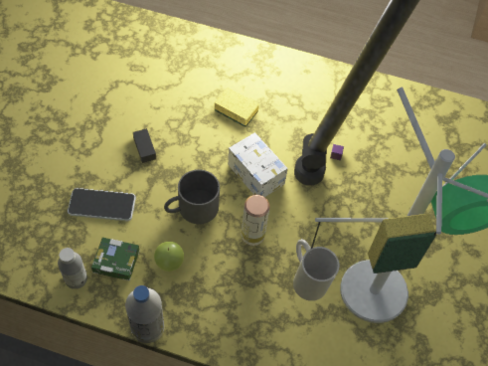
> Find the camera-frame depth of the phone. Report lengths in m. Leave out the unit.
1.57
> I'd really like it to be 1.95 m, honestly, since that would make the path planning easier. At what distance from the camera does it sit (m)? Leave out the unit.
1.57
